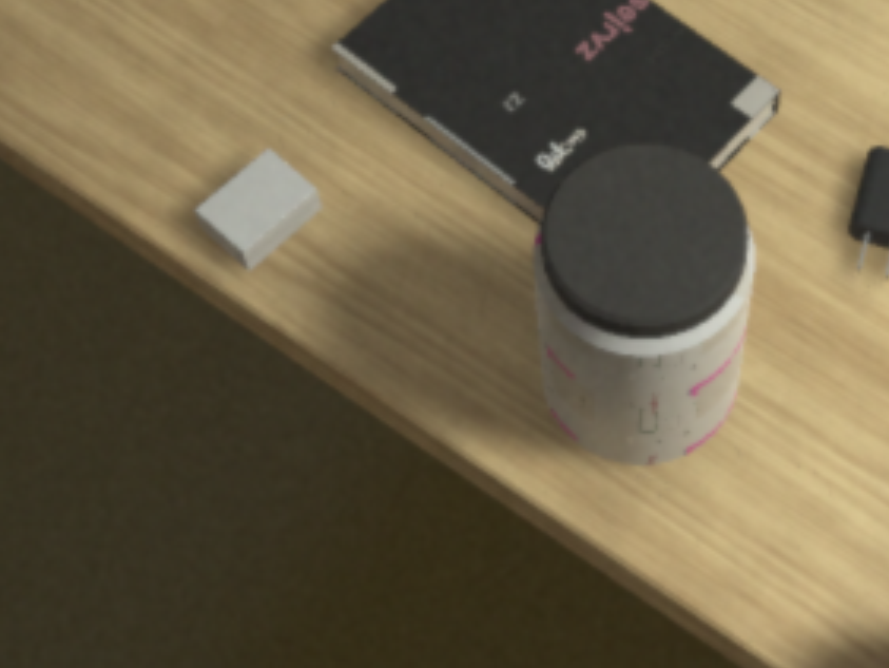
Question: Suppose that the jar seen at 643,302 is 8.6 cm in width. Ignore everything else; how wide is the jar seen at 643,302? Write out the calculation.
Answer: True size = 8.6 cm (as stated)
There's nothing to calculate: the width is 8.6 cm.
